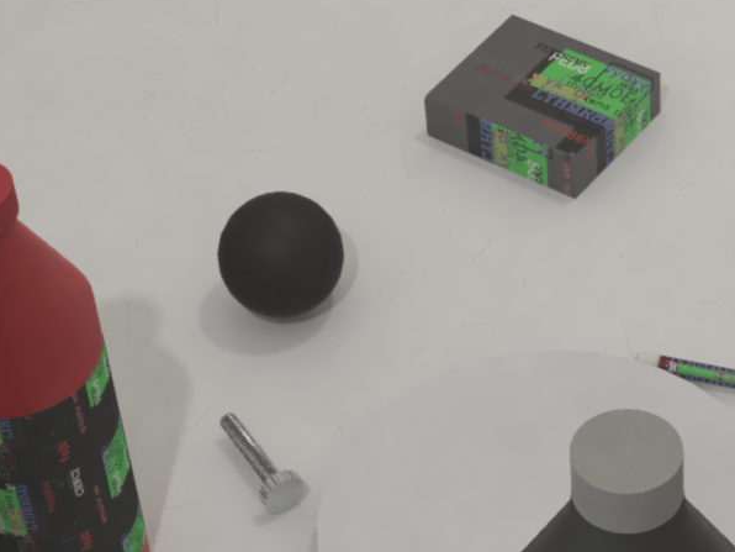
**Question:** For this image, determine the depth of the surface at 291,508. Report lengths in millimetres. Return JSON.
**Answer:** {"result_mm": 1094}

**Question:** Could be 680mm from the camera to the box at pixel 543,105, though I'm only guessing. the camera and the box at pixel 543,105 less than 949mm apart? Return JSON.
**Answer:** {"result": false}

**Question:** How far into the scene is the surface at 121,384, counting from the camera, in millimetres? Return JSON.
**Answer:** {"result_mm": 1155}

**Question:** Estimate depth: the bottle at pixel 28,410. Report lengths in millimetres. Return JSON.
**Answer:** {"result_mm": 969}

